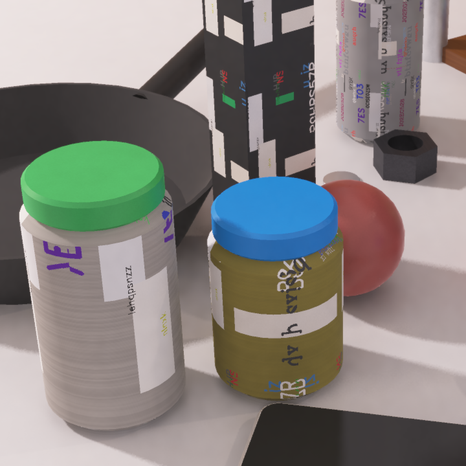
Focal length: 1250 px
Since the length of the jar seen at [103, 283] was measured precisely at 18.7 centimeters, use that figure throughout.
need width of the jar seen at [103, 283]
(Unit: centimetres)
Roughly 9.2 centimeters
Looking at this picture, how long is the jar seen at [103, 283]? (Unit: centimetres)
18.7 centimeters
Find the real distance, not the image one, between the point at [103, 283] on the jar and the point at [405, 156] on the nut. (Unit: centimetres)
Roughly 41.7 centimeters
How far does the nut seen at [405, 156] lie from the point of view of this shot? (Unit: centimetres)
Roughly 110 centimeters
